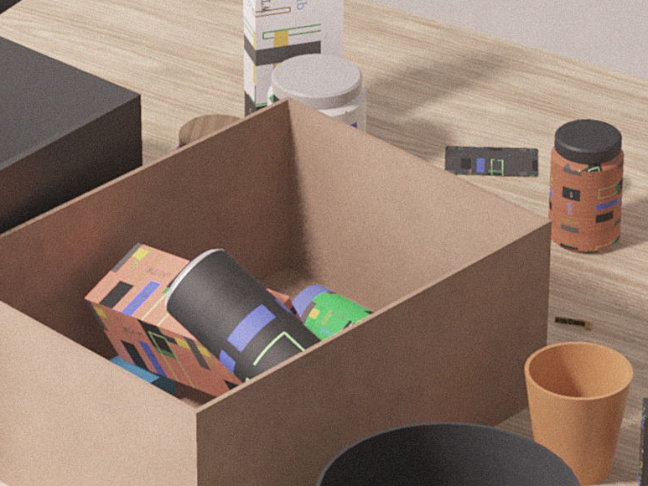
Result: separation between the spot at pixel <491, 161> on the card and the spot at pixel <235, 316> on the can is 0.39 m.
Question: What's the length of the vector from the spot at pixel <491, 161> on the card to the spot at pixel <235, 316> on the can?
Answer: 0.39 m.

